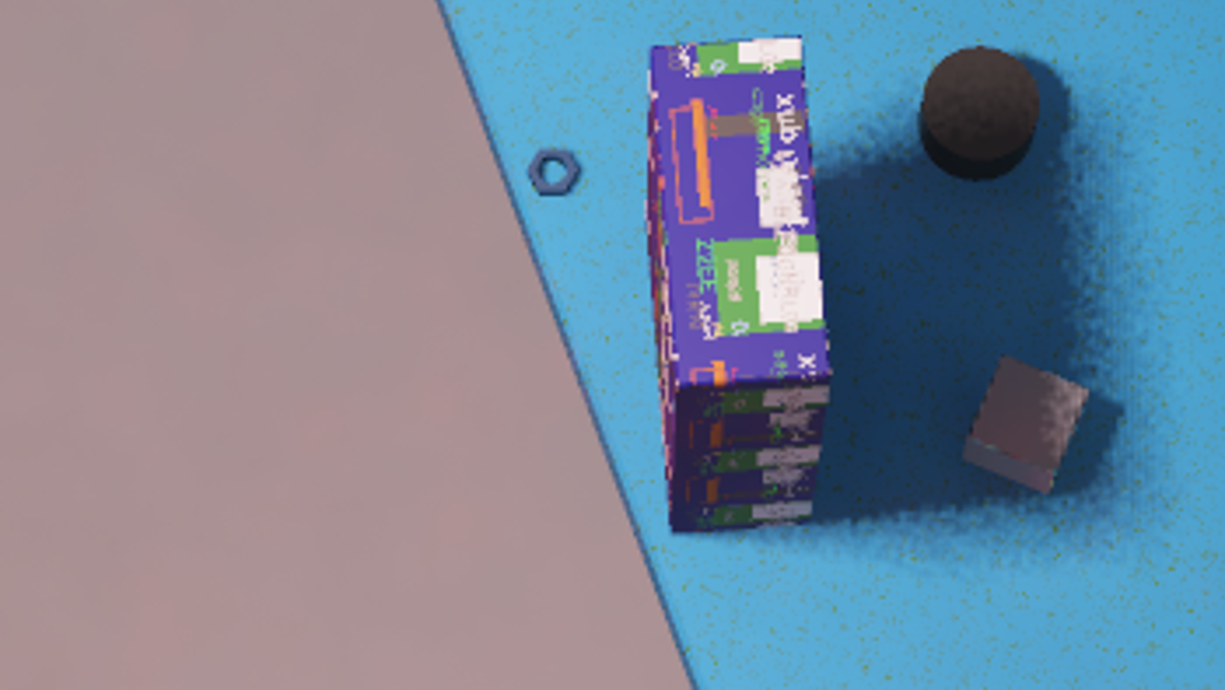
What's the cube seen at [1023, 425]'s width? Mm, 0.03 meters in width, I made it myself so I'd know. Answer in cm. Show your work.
Real size = 3.0 cm (given)
Answer: 3.0 cm
